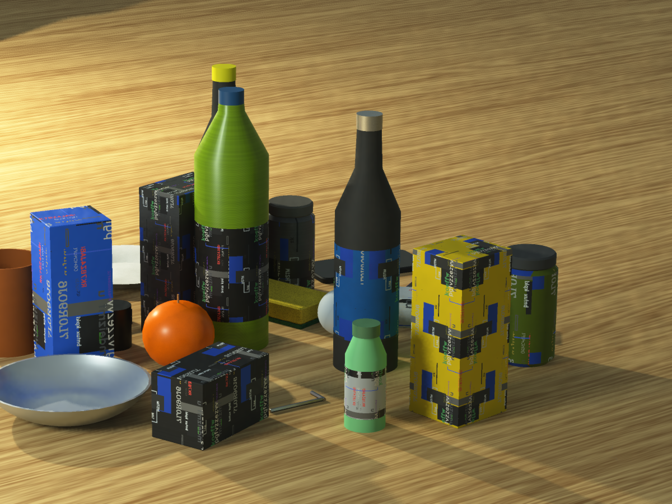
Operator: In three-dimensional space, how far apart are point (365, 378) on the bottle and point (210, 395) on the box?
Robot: Roughly 0.17 m
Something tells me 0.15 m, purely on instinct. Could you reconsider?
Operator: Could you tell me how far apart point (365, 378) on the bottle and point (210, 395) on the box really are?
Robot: Roughly 0.17 m
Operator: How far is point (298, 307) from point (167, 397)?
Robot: Roughly 0.4 m
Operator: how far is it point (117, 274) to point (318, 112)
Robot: Roughly 1 m
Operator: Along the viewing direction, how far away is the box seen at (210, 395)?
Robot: Roughly 2.2 m
